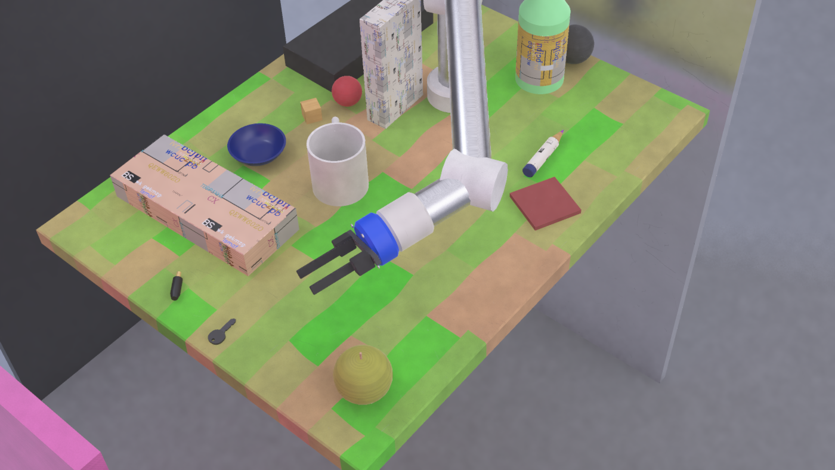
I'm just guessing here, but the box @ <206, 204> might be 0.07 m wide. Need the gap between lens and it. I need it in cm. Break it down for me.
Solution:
Actual span ≈ 10.4 cm
Edge pixels: (183, 236), (225, 168)
Span in pixels = √((225 − 183)² + (236 − 168)²) = 80 px
Focal length ≈ 1080 px
Depth = focal length × actual span ÷ span in pixels = 1080 × 10.4 ÷ 80 = 140.4 cm
